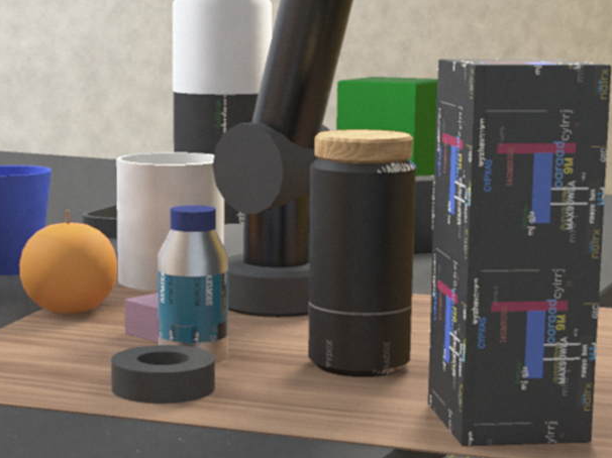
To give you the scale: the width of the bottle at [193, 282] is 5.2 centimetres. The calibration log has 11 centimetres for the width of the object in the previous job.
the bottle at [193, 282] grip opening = 5.2 centimetres
